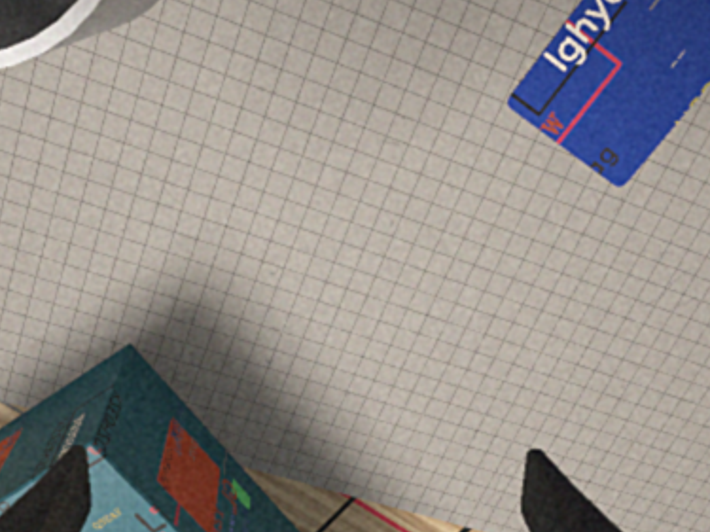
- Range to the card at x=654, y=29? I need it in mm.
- 241 millimetres
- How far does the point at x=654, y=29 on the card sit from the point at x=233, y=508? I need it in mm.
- 218 millimetres
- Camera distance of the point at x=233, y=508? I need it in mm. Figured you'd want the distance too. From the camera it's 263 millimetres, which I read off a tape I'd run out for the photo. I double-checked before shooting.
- 263 millimetres
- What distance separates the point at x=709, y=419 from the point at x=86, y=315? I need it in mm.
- 250 millimetres
